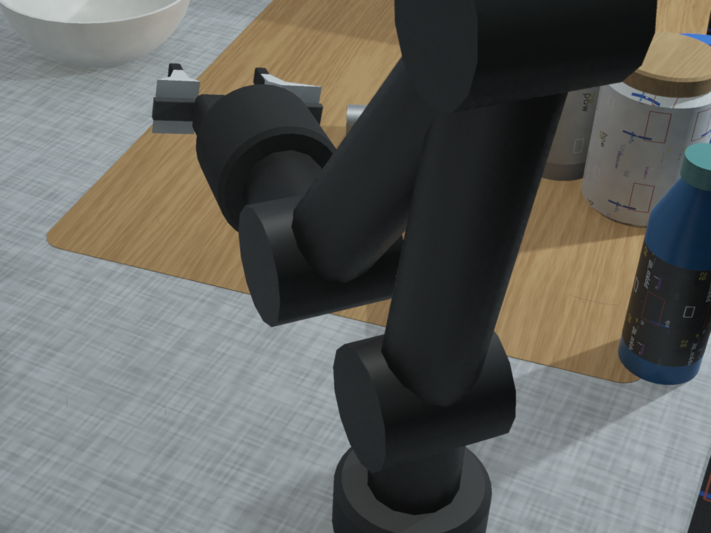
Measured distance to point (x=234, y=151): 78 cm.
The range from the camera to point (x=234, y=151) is 78 cm.
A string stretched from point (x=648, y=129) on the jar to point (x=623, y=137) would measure 2.6 cm.
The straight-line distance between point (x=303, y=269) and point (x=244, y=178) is 12.7 cm.
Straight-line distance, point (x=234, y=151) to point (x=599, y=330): 34.8 cm.
